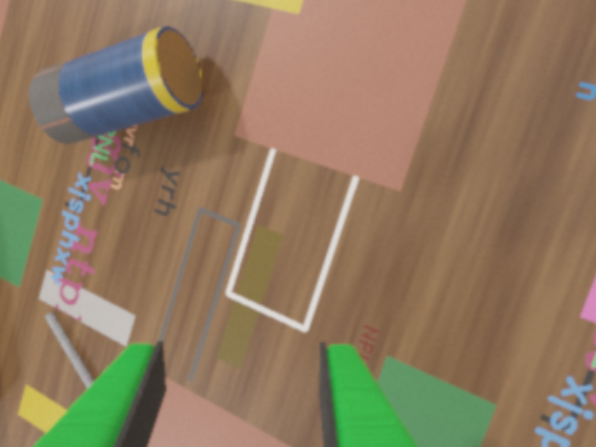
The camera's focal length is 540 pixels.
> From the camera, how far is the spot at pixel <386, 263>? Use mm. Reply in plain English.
The spot at pixel <386, 263> sits about 158 mm away.
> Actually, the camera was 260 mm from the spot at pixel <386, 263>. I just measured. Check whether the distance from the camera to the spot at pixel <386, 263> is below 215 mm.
no
